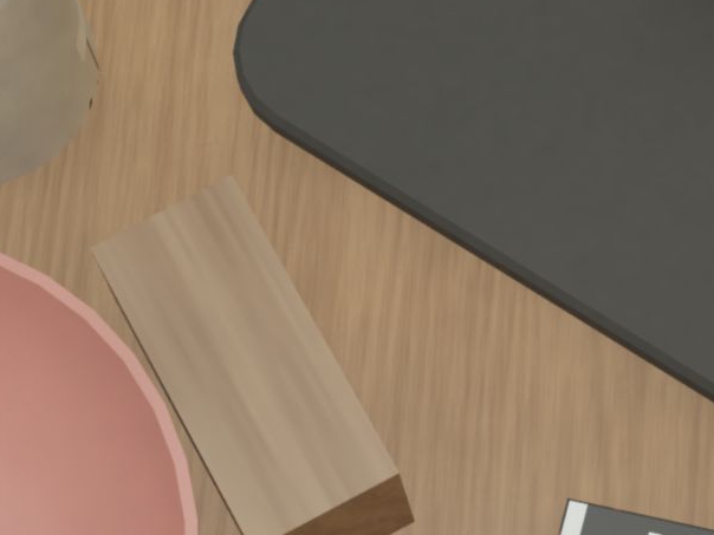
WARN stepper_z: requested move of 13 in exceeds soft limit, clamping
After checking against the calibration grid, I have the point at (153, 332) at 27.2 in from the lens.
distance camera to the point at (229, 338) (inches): 27.1
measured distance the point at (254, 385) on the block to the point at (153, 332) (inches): 0.9
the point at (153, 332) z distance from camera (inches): 27.2
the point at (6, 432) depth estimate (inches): 27.9
